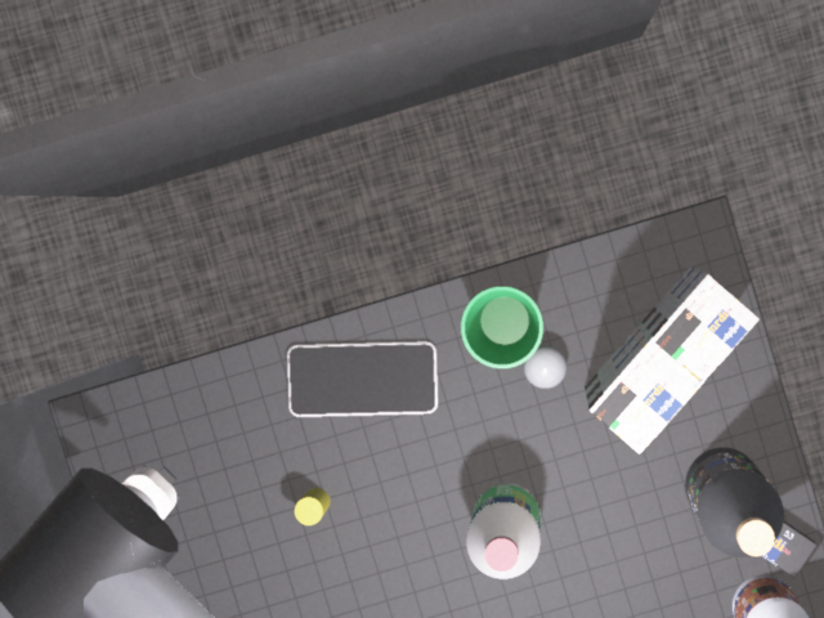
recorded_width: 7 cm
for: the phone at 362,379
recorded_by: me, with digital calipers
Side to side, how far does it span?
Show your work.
Actual span ~ 7.0 cm (your figure)
Answer: 7.0 cm
